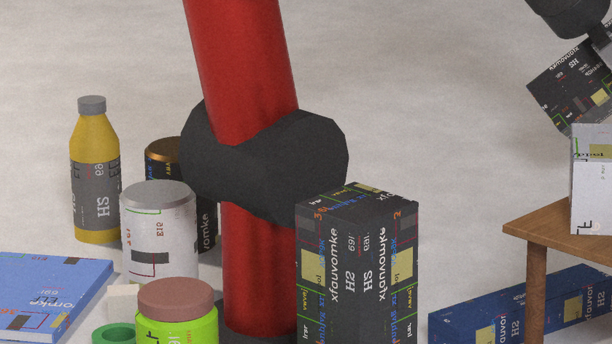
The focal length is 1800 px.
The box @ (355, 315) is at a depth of 1.41 meters.
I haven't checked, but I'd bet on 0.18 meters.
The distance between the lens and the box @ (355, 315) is 1.41 meters.
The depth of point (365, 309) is 1.41 meters.
